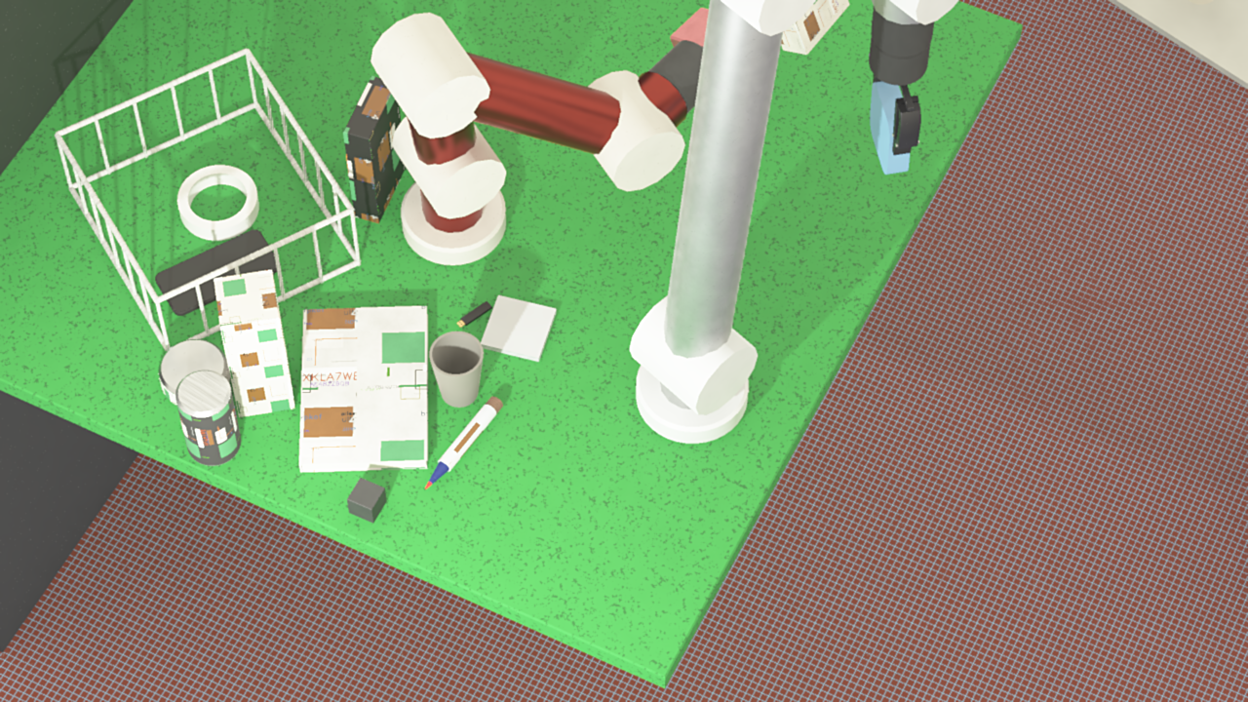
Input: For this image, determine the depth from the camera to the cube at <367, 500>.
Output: 354cm
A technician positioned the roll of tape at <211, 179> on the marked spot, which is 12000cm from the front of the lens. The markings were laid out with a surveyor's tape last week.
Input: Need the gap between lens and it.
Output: It looks closer to 383cm, so I'd double-check that 12000cm.
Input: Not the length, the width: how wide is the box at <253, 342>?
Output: 7cm
